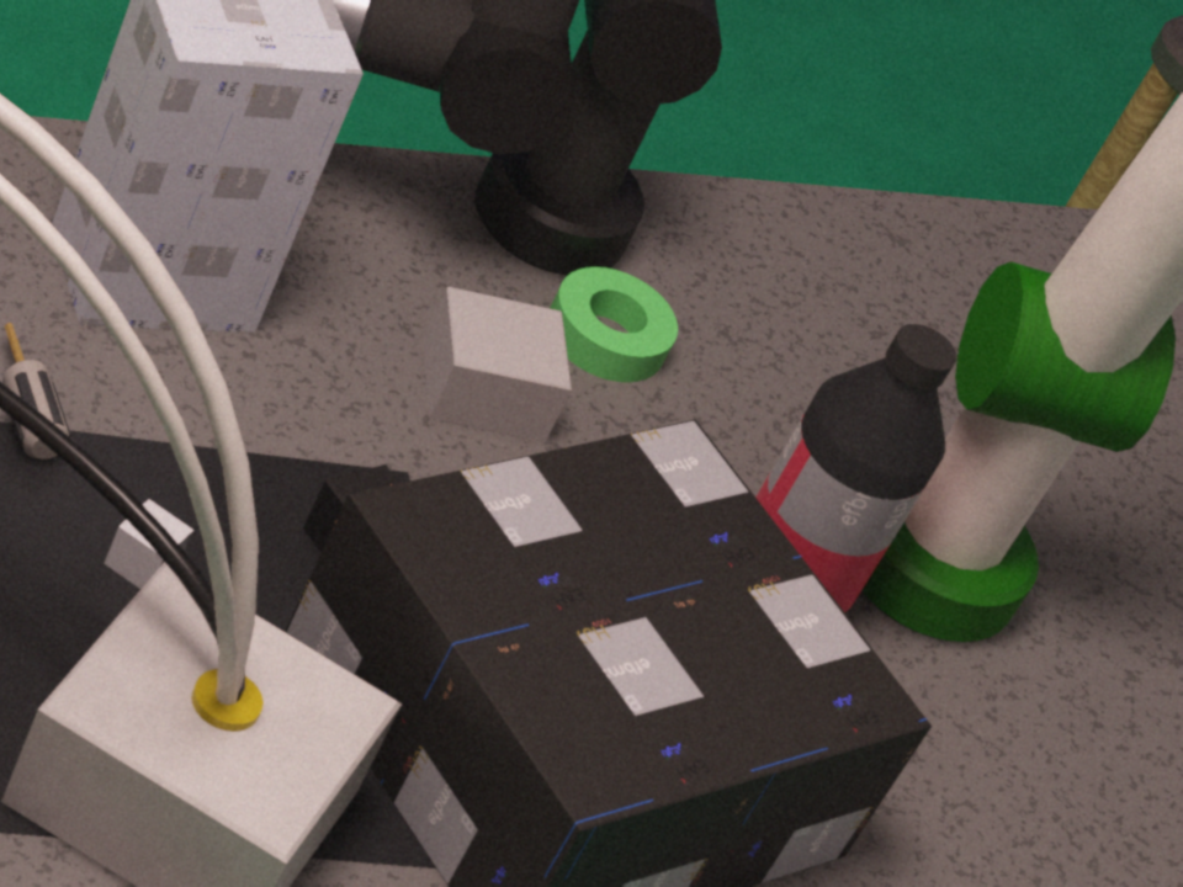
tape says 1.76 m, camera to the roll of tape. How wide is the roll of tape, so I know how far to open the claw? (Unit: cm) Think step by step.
Distance ≈ 176.0 cm (from the question)
Edge pixels: (555, 297), (667, 353)
Span in pixels = √((667 - 555)² + (353 - 297)²) = 125 px
Focal length ≈ 3440 px
Real span = distance × span in pixels / focal length = 176.0 × 125 / 3440 = 6.4 cm
